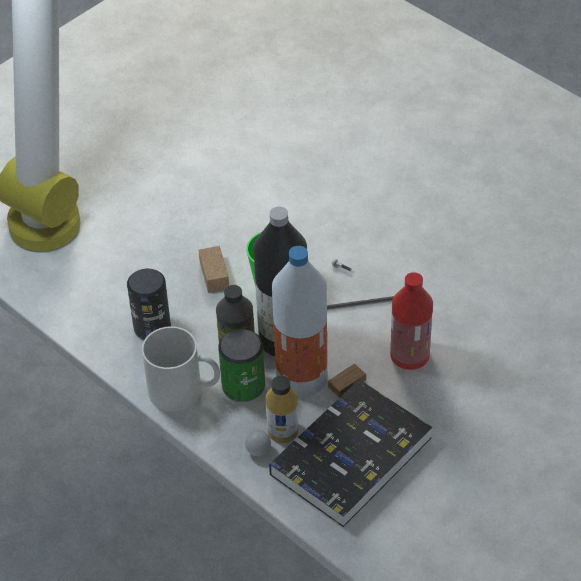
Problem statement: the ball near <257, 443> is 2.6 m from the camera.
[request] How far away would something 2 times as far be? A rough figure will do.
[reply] 5.2 m
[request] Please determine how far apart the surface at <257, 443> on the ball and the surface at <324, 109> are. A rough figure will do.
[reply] 0.9 m
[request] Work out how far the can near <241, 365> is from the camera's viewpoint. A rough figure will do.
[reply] 2.6 m
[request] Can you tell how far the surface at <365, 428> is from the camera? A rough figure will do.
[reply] 2.6 m
